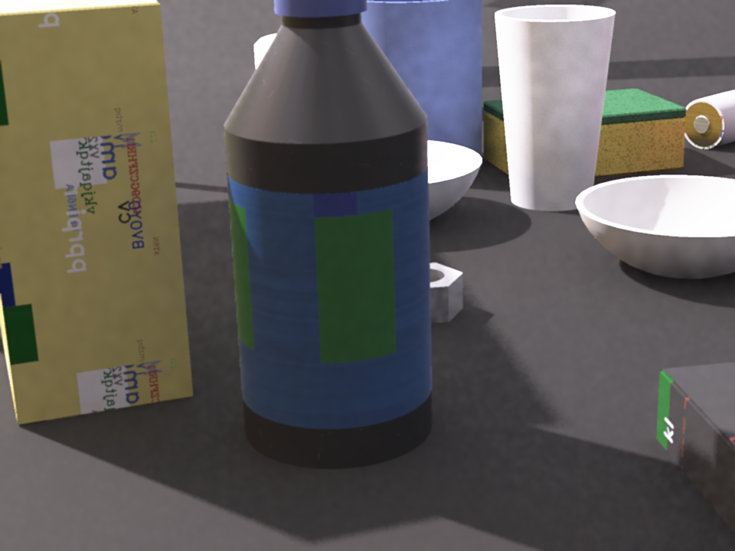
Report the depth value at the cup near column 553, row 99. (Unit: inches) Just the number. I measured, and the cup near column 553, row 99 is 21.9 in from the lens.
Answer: 21.9
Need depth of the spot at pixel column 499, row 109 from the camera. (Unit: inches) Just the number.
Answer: 25.2
